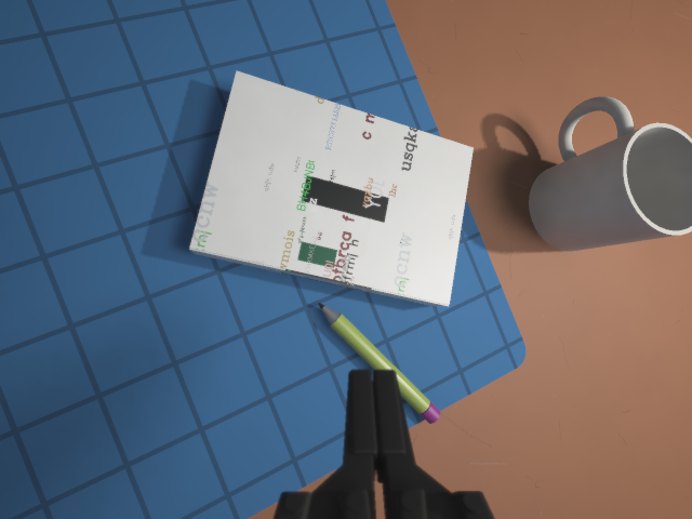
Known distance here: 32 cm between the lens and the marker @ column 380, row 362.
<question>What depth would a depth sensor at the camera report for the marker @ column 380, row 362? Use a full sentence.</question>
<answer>Seen from the camera, the marker @ column 380, row 362 lies at a depth of 32 cm.</answer>
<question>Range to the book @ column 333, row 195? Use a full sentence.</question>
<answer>Along the camera's viewing axis, the book @ column 333, row 195 is 30.8 cm out.</answer>
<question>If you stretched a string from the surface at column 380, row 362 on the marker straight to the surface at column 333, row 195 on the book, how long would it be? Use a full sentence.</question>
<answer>As the crow flies, the surface at column 380, row 362 on the marker to the surface at column 333, row 195 on the book is 14.3 cm.</answer>
